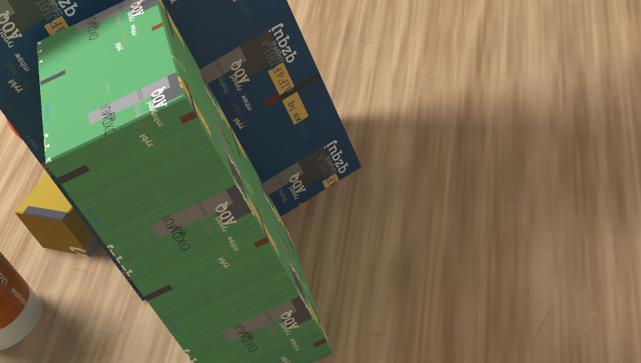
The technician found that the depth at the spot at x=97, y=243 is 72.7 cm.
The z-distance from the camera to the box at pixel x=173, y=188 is 48.3 cm.
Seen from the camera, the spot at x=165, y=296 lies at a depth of 52.3 cm.
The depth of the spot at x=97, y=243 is 72.7 cm.
